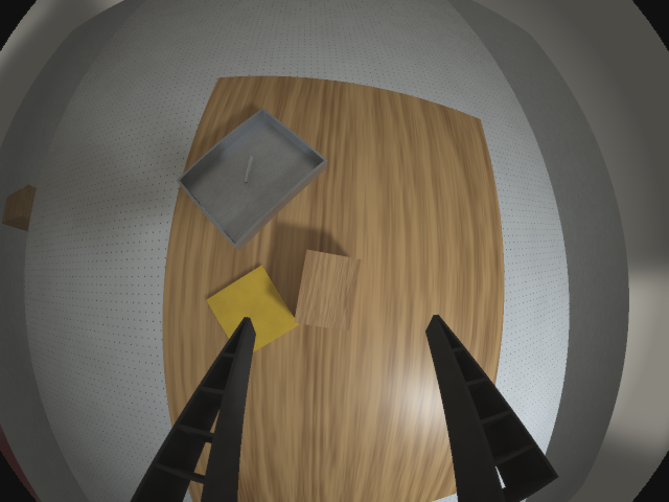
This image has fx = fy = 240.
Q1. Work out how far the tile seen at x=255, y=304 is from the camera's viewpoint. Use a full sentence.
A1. The tile seen at x=255, y=304 sits 9.1in from the camera.

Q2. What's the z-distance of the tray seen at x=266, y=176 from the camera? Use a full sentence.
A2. The depth of the tray seen at x=266, y=176 is 10in.

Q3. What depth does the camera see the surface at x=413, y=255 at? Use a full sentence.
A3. The camera is separated from the surface at x=413, y=255 by 10.5in.

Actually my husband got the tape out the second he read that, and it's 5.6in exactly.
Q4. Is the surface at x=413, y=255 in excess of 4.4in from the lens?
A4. Yes.

